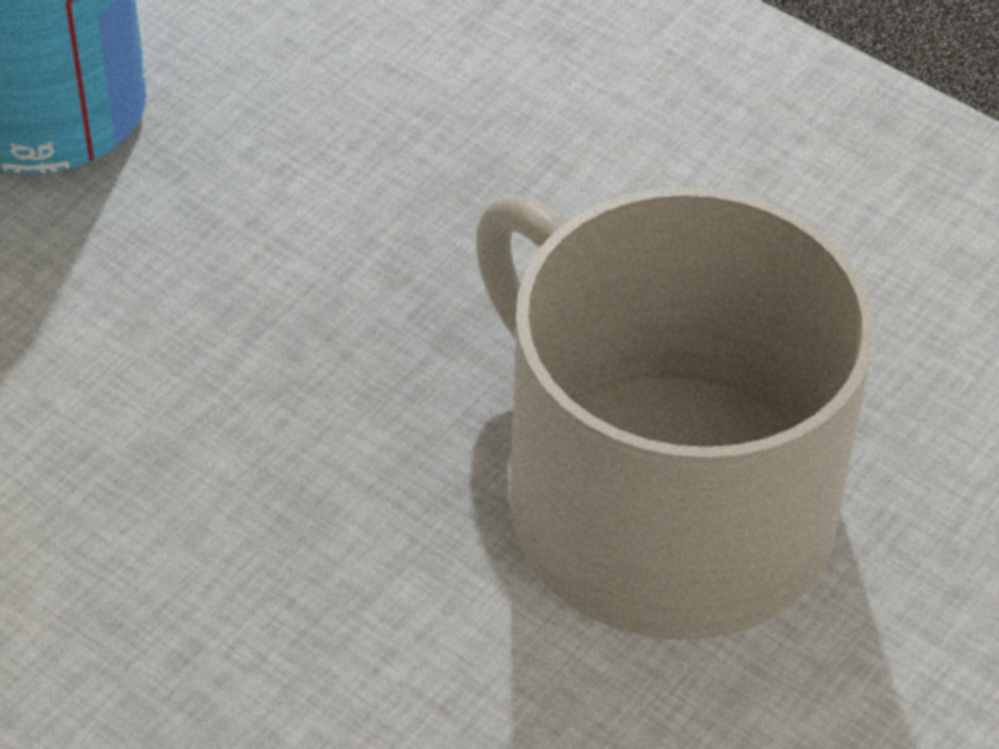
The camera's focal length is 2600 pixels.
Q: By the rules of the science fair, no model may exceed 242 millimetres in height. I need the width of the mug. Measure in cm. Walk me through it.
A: Depth ≈ 66.0 cm
Edges: (514, 421), (860, 405)
Size in the image = √((860 - 514)² + (421 - 405)²) = 346 px
Physical size = depth × size in the image / focal length = 66.0 × 346 / 2600 = 8.8 cm
